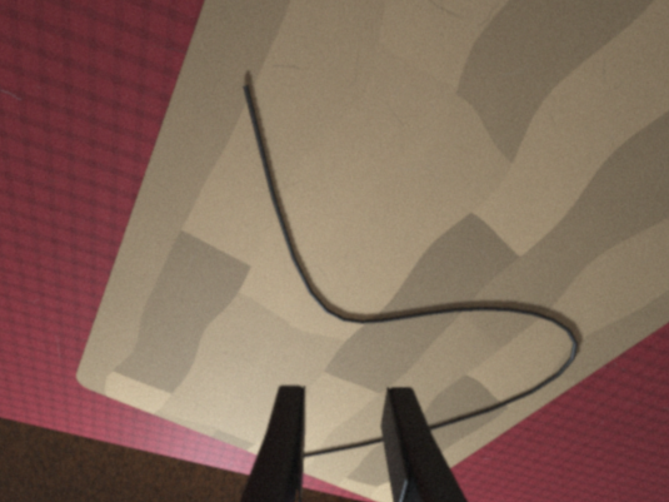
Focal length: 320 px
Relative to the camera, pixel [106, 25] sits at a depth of 6in.
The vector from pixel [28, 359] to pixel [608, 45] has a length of 18in.
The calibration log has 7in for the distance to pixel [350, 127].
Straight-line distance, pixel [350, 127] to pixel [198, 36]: 3in.
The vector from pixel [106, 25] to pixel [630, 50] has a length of 10in.
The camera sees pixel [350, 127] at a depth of 7in.
